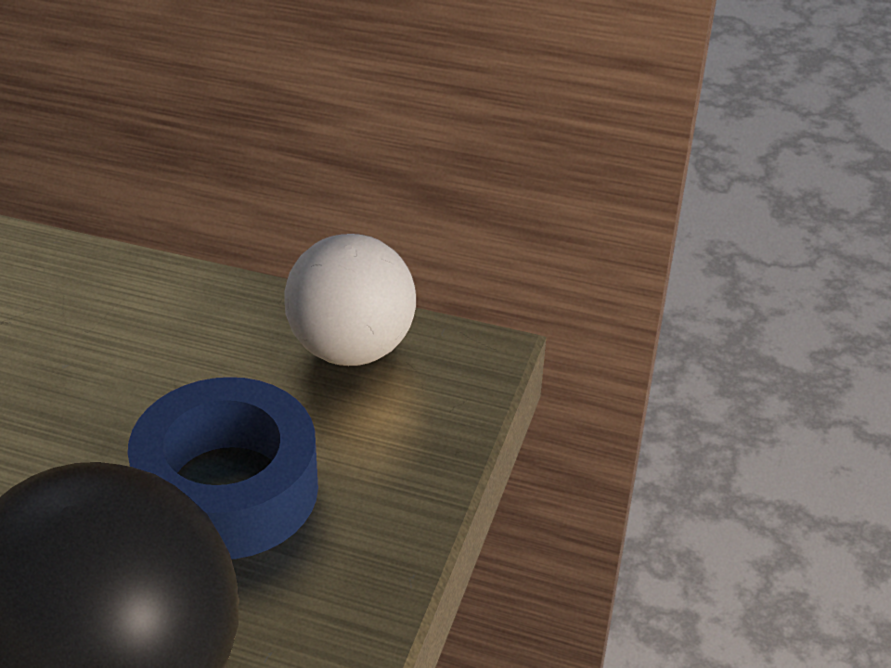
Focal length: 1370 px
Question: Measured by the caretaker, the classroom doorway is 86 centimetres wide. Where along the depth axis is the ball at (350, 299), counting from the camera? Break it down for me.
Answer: Real size ~ 3.9 cm
Opposite edges: (284, 299), (415, 299)
Apparent size = 415 - 284 = 131 px
Depth = focal length * real size / apparent size = 1370 * 3.9 / 131 = 40.8 cm
